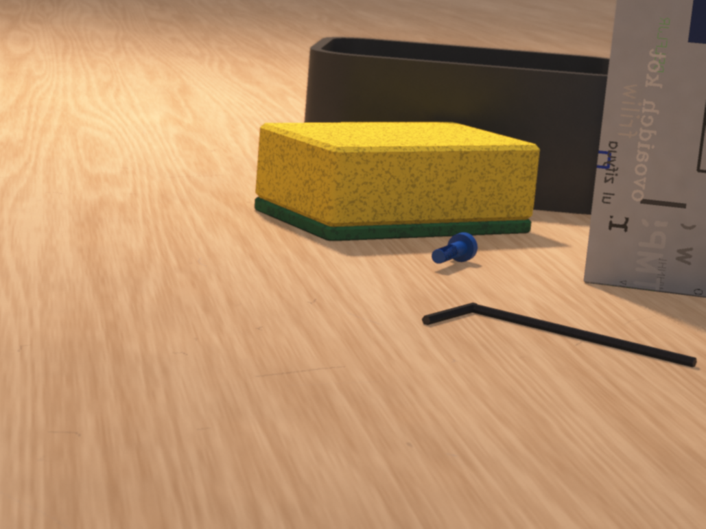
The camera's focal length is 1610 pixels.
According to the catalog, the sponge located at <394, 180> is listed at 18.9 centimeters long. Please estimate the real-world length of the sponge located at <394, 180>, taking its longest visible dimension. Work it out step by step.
True size = 18.9 cm (from the question)
Answer: 18.9 cm
